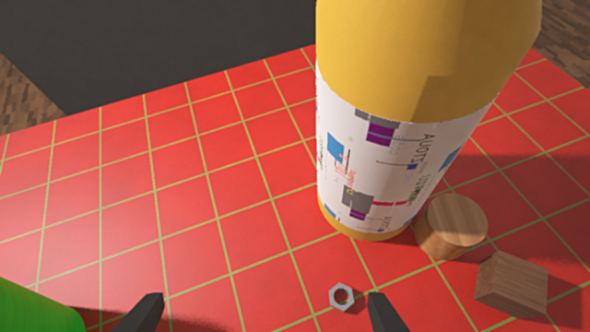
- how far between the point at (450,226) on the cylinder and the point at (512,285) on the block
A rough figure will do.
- 4 cm.
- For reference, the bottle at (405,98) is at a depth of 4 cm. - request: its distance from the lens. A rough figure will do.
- 4 cm.
